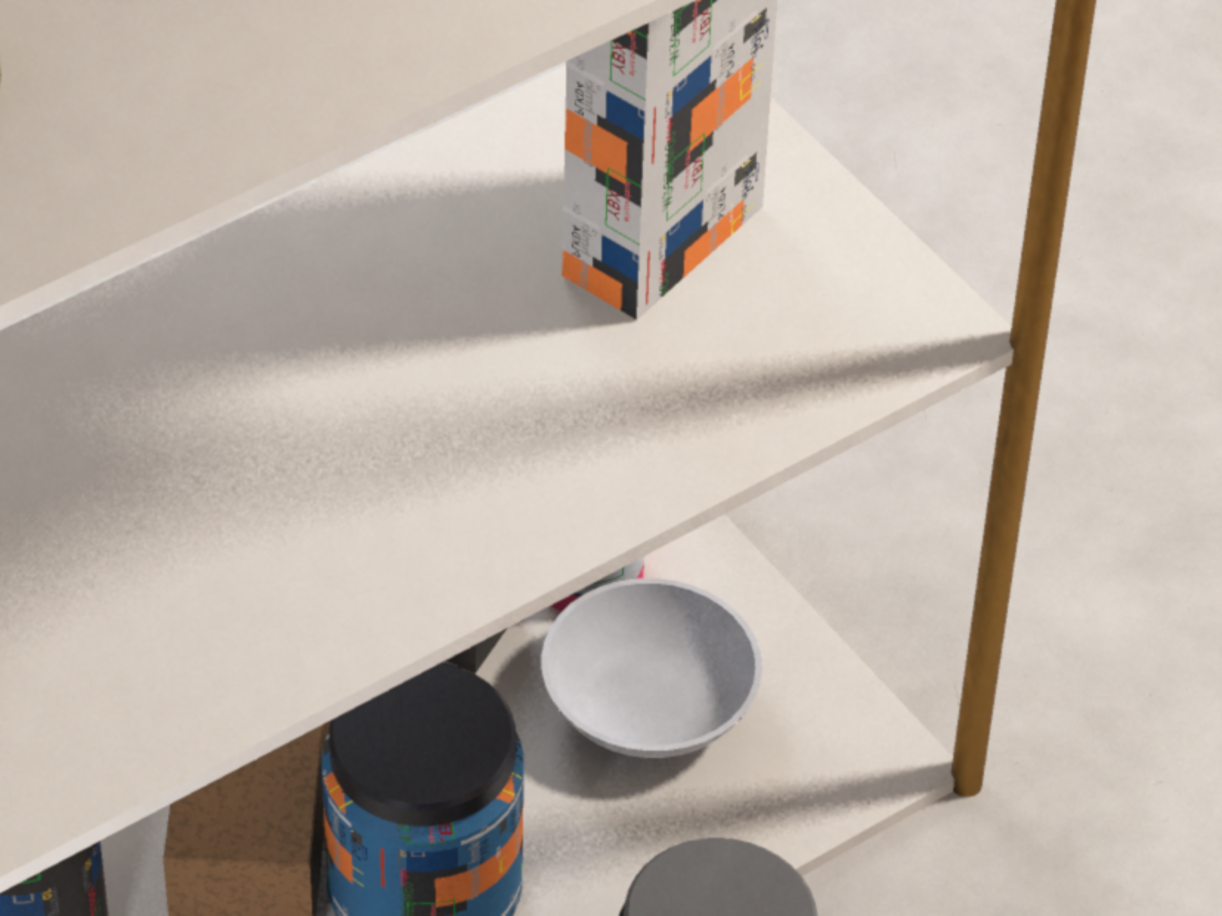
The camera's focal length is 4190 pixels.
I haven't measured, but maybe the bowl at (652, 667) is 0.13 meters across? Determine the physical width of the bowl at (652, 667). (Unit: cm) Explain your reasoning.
Distance from the camera ≈ 187.9 cm
Edge pixels: (543, 667), (761, 667)
Size in the image = 761 - 543 = 218 px
True size = distance from the camera · size in the image / focal length = 187.9 · 218 / 4190 = 9.8 cm
